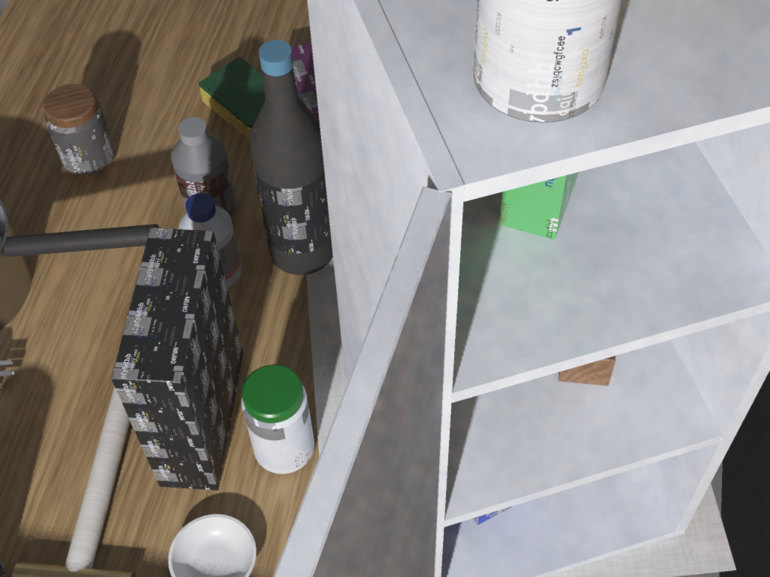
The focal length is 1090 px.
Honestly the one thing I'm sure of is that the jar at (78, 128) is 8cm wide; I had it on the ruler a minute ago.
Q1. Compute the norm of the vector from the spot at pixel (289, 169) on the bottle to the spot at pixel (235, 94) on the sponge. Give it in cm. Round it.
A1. approx. 38cm

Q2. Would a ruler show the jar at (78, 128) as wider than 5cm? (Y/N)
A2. Y

